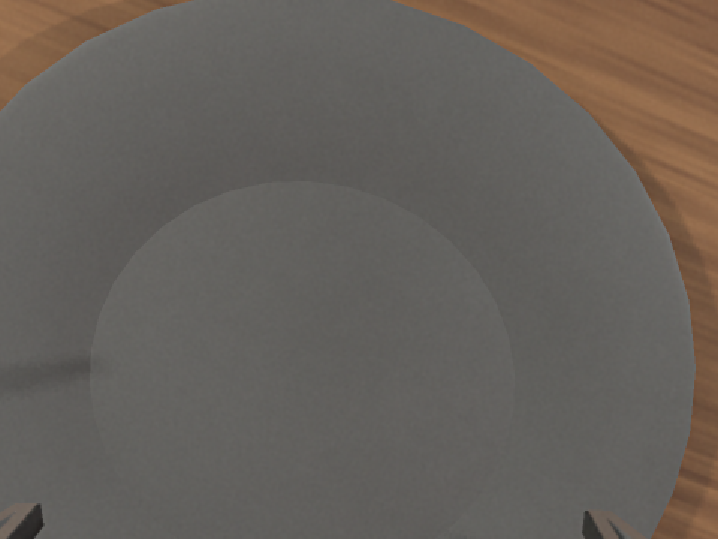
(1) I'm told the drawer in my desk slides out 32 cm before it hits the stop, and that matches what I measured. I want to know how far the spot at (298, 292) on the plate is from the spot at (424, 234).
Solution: Around 4.3 cm
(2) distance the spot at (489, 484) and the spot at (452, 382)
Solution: Around 3.9 cm
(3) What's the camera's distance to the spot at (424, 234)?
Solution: Around 18 cm
